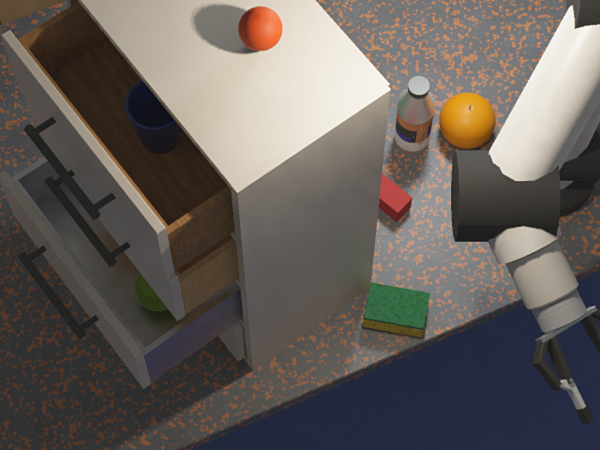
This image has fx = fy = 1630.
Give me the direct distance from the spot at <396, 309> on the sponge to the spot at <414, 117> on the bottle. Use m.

0.28 metres.

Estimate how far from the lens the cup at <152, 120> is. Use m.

1.95 metres.

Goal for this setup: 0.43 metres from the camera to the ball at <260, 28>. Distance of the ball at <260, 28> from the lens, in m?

1.79 metres.

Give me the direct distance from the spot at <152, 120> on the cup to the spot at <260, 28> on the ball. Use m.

0.23 metres.

